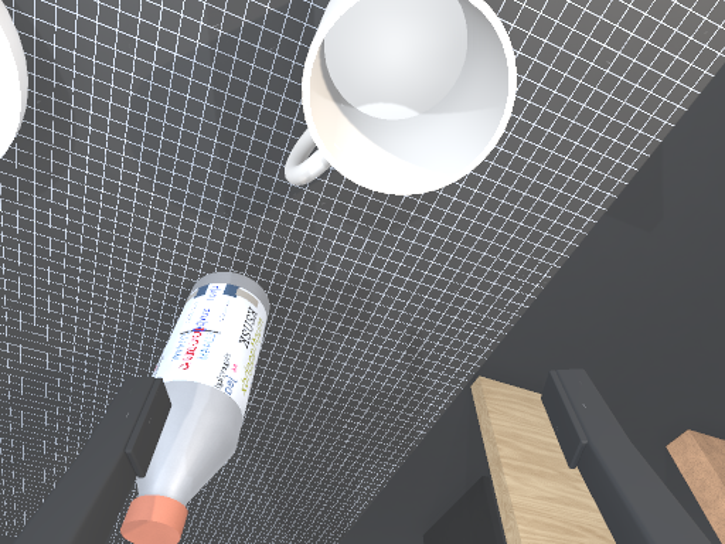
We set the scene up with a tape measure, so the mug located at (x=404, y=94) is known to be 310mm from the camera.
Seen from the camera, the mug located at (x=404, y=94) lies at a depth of 310mm.
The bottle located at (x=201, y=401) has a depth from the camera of 297mm.
